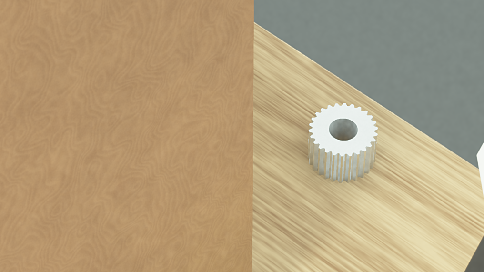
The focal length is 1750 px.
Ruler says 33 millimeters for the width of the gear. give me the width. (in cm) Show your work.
Physical size = 3.3 cm (your figure)
No estimate is needed, so the answer is 3.3 cm.
